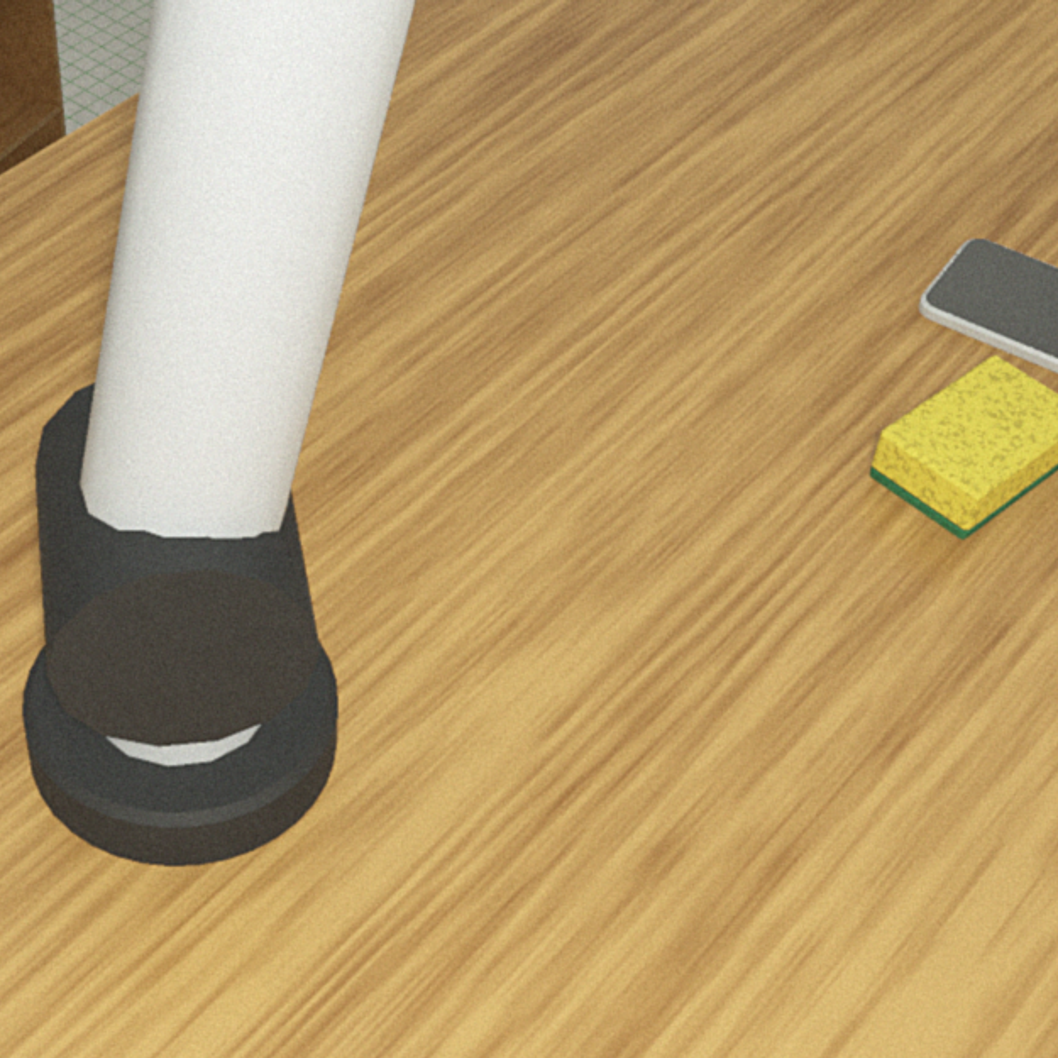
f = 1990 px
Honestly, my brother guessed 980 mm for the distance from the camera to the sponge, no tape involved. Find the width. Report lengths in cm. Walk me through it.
Distance ≈ 93.7 cm
Opposite edges: (940, 392), (1018, 498)
Apparent span = √((1018 - 940)² + (498 - 392)²) = 132 px
Physical span = distance · apparent span / focal length = 93.7 · 132 / 1990 = 6.2 cm
